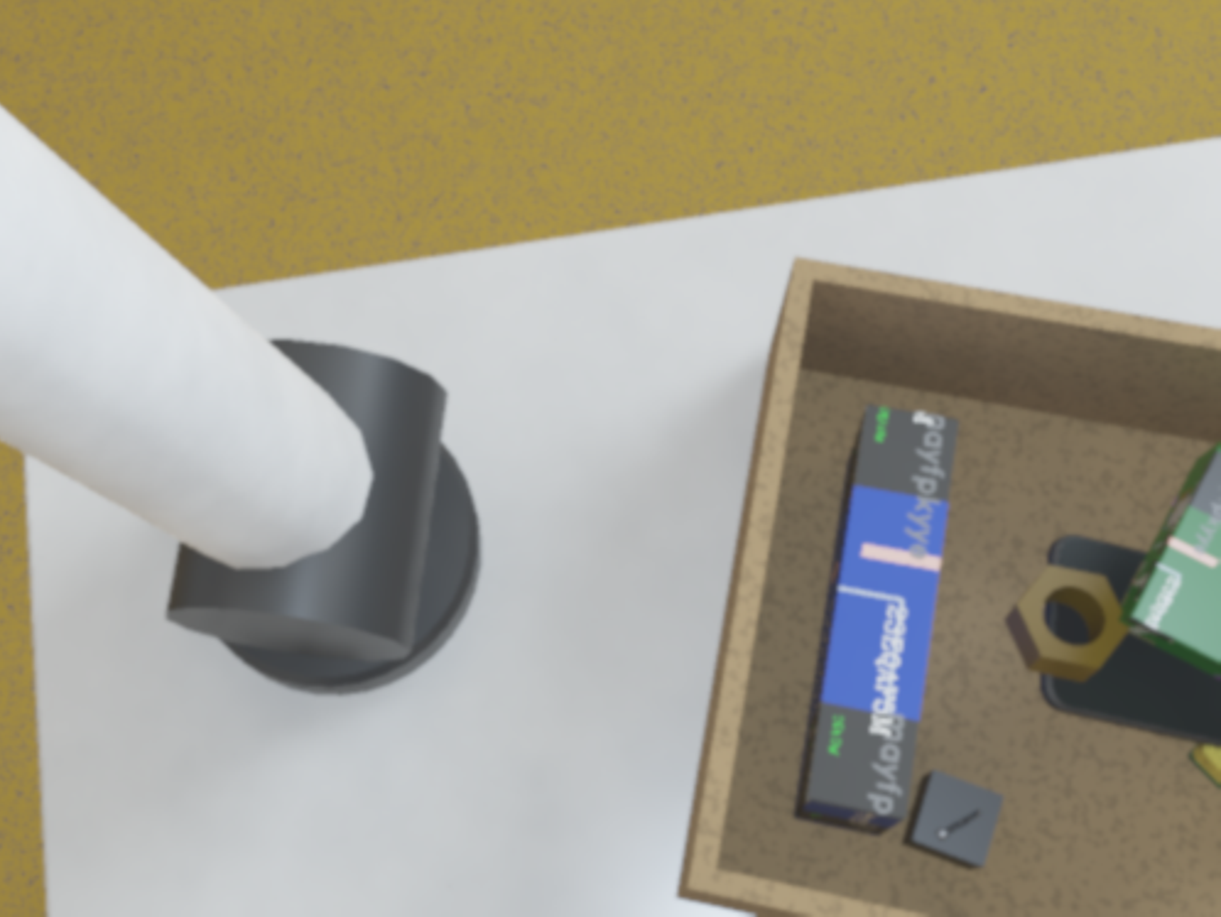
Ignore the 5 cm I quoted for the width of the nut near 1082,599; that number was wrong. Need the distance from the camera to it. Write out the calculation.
True span ≈ 3.8 cm
Endpoints: (1026, 591), (1106, 655)
Apparent span = √((1106 − 1026)² + (655 − 591)²) = 102 px
Focal length ≈ 1790 px
Distance from the camera = focal length × true span / apparent span = 1790 × 3.8 / 102 = 66.7 cm
